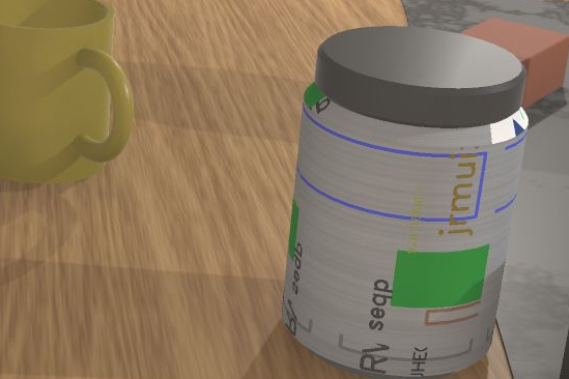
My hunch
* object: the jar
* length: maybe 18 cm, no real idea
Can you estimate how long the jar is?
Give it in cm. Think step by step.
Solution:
Depth ≈ 53.3 cm
Opposite edges: (371, 377), (429, 29)
Size in pixels = √((429 - 371)² + (377 - 29)²) = 353 px
Focal length ≈ 1410 px
Physical size = depth × size in pixels / focal length = 53.3 × 353 / 1410 = 13.3 cm
